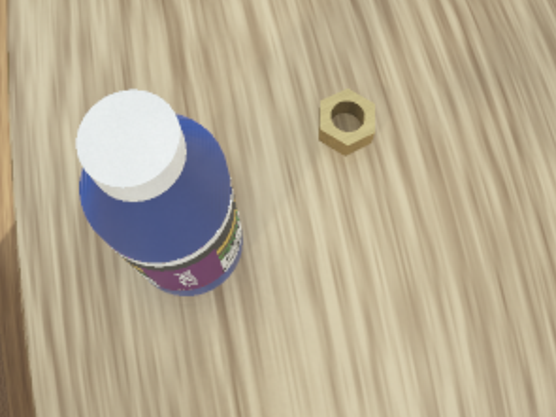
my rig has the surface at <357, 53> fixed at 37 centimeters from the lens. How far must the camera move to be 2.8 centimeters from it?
34.2 centimeters
